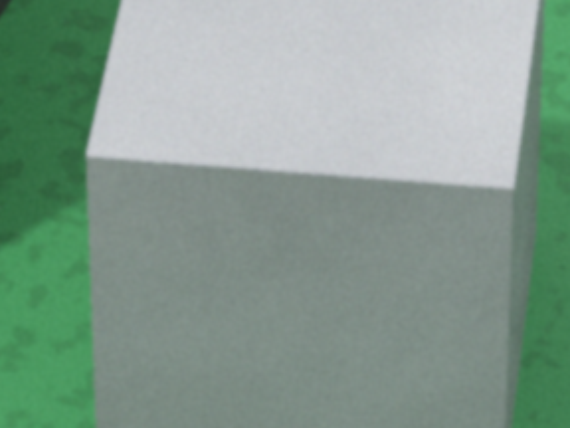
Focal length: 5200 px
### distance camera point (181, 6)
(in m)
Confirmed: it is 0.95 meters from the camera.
0.95

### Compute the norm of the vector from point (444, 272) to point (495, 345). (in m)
0.019

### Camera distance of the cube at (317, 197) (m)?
0.918

